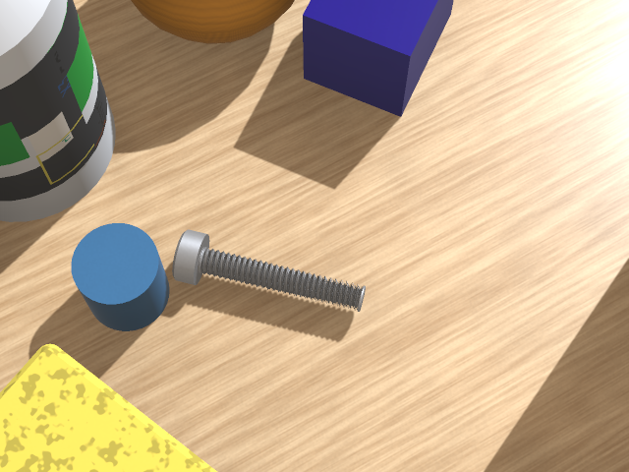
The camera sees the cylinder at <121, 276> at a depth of 286 mm.
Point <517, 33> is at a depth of 344 mm.
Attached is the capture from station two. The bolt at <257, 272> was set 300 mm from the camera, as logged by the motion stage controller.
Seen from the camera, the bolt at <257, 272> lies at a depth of 300 mm.
